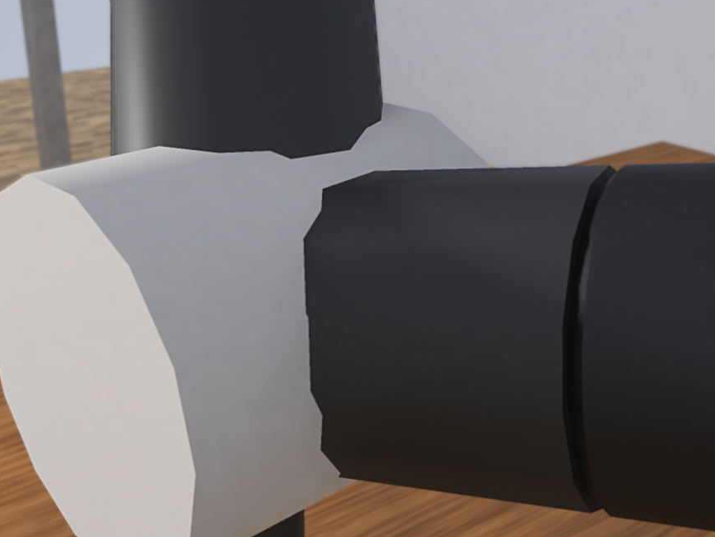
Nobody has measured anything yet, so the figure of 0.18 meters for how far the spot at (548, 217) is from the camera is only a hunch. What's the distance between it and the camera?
About 0.15 meters

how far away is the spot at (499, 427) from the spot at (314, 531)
About 0.41 meters

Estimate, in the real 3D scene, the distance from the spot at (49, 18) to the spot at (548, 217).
About 3.288 meters

